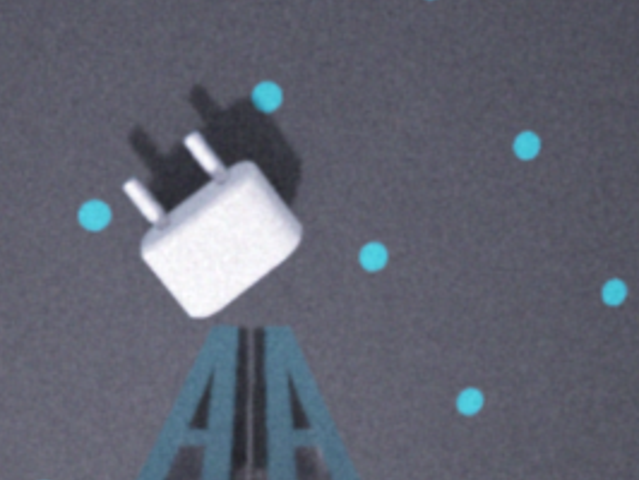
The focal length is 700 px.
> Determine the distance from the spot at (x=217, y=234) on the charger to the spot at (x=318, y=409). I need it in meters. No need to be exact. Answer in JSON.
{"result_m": 0.09}
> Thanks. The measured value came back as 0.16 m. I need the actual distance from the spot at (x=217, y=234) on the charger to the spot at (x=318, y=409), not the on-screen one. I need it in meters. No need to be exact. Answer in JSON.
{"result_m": 0.16}
